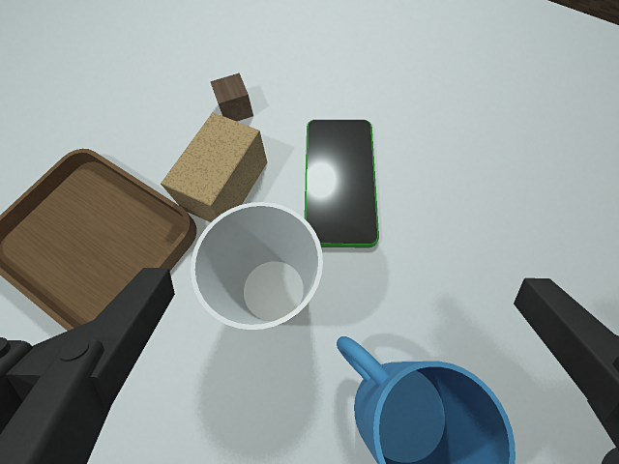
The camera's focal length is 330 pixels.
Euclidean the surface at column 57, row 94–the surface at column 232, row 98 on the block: 23.1 centimeters
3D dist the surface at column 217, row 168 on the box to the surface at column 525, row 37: 42.7 centimeters
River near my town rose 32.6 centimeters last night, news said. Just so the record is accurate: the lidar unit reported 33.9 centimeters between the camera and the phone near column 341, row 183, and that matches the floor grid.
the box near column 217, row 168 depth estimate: 29.4 centimeters
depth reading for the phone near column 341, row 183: 33.9 centimeters
